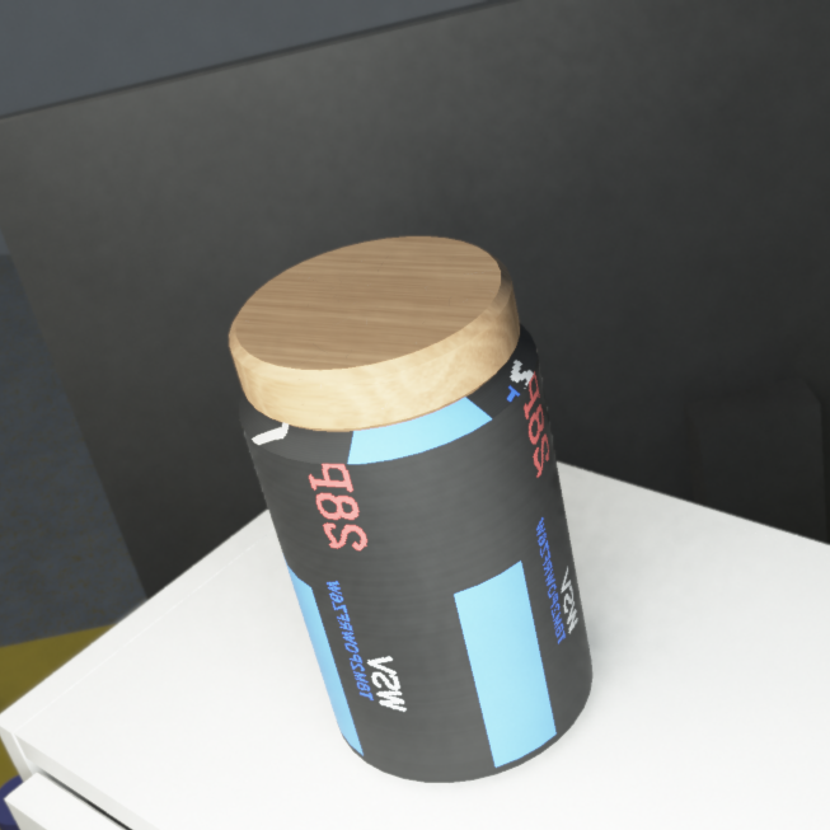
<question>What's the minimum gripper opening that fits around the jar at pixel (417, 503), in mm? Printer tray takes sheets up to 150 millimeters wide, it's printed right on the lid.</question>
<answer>In reality, the jar at pixel (417, 503) is 65 millimeters wide.</answer>
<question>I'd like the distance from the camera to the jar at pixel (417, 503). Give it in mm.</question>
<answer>The scene depth at the jar at pixel (417, 503) is 295 millimeters.</answer>
